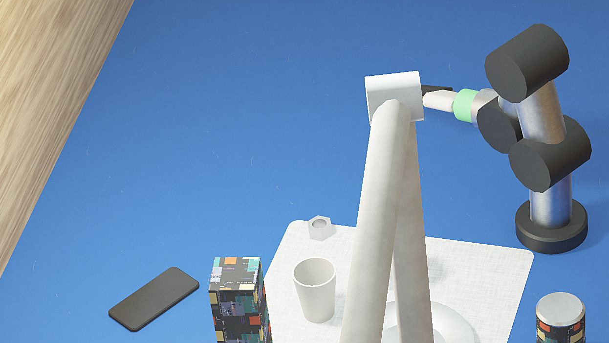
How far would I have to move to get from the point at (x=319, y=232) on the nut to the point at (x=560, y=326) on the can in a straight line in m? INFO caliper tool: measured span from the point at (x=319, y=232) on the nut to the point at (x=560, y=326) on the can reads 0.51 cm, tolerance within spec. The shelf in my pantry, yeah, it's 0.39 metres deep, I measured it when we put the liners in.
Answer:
I think there's been a mix-up: it looks like 0.51 metres, not 0.51 cm.
